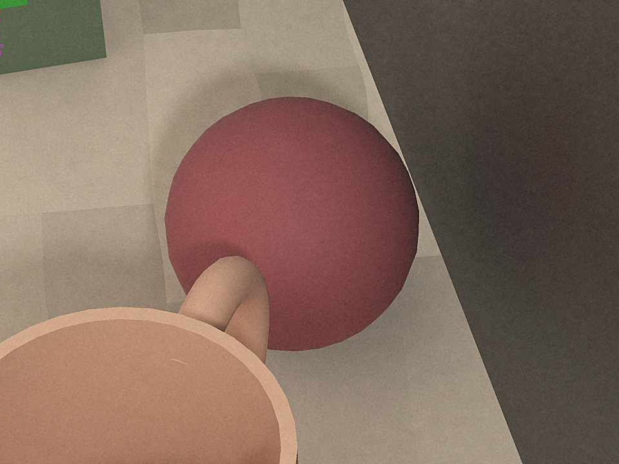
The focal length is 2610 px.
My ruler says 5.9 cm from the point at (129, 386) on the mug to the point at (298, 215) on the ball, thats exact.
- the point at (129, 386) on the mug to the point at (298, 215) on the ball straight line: 5.9 cm.
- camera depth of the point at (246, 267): 52.6 cm.
